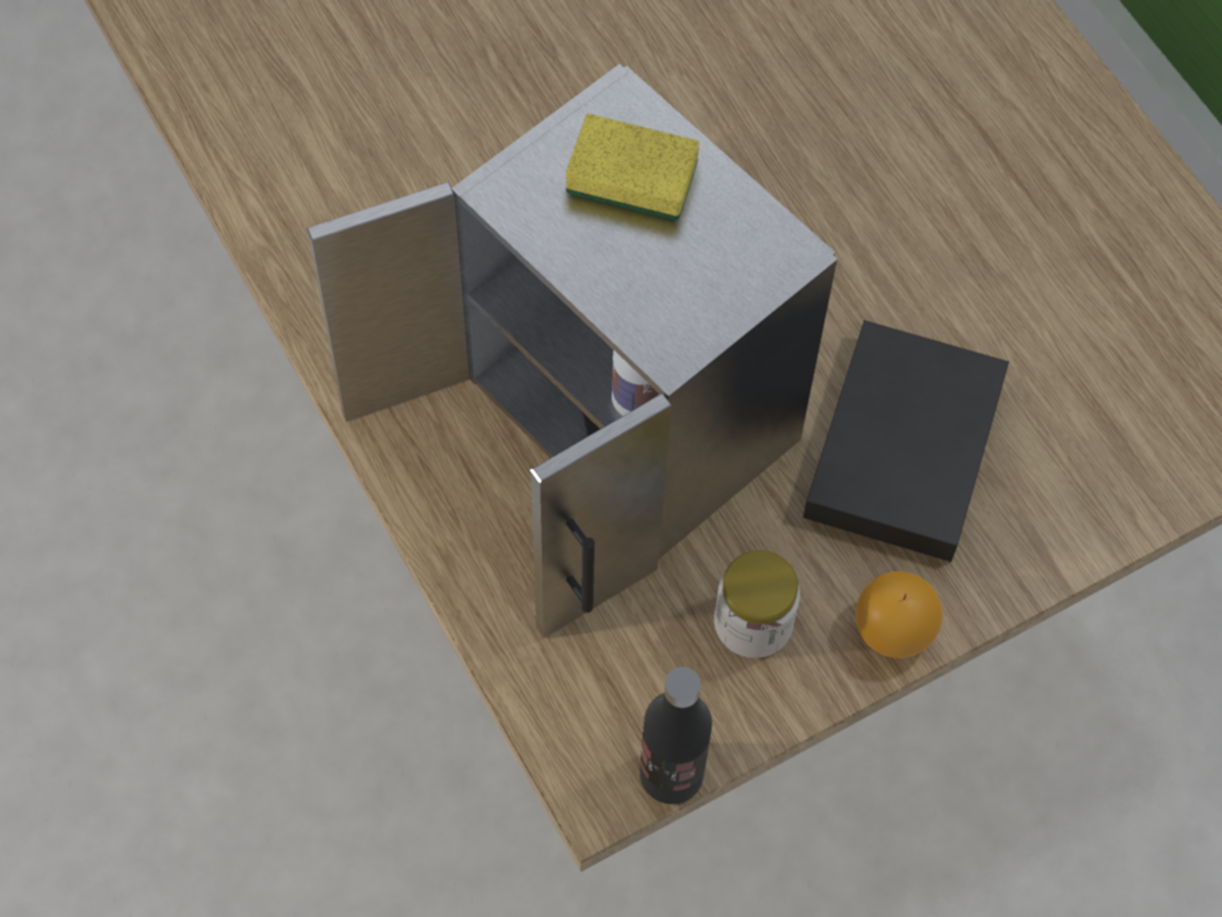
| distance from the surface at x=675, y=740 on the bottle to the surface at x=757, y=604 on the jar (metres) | 0.18 |
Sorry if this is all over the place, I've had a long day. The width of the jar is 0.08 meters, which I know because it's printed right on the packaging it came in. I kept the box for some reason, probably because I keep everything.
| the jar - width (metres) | 0.08 |
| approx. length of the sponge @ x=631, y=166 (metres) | 0.11 |
